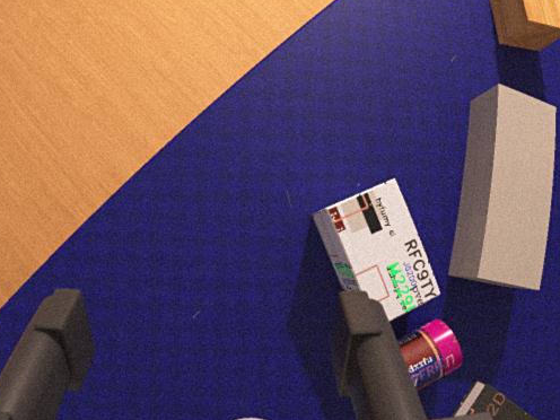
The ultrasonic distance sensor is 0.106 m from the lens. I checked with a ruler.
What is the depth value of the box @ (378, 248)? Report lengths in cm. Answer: approx. 23.3 cm
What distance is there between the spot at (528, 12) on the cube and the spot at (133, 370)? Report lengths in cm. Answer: approx. 34.4 cm
